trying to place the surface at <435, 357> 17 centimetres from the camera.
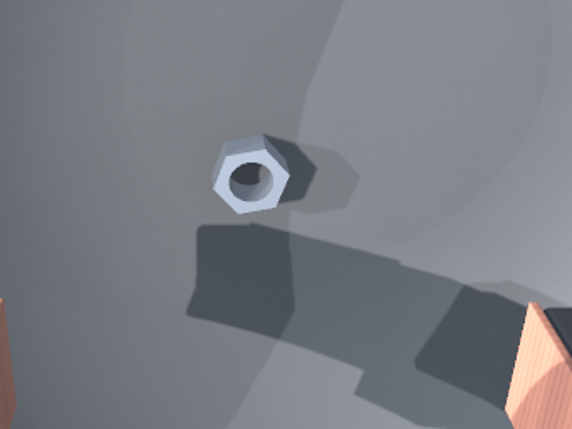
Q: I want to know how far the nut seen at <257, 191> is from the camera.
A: Roughly 16.9 centimetres from the viewpoint.
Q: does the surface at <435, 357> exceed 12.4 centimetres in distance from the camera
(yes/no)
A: Yes
